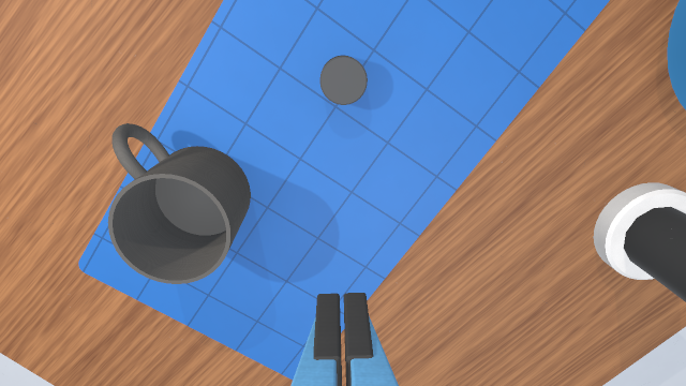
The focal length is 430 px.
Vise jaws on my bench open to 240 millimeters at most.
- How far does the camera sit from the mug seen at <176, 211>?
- 380 millimeters
